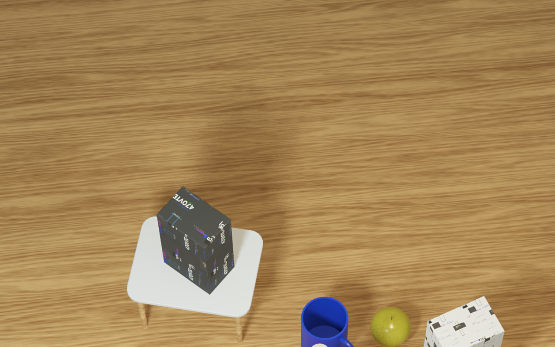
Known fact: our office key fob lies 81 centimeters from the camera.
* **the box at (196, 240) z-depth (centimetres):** 256
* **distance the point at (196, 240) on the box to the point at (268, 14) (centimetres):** 68
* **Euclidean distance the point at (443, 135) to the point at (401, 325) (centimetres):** 40
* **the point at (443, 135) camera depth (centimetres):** 298
